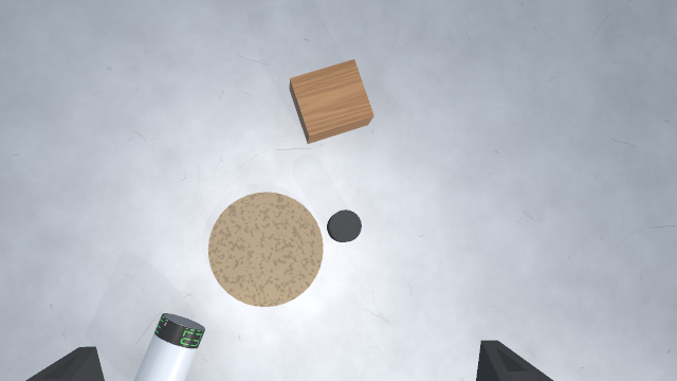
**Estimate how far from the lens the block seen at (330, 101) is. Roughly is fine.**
16 inches

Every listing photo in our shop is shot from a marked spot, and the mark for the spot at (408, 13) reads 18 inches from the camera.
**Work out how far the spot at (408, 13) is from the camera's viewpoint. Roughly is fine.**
18 inches

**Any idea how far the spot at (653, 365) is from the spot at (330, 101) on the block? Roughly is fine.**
14 inches

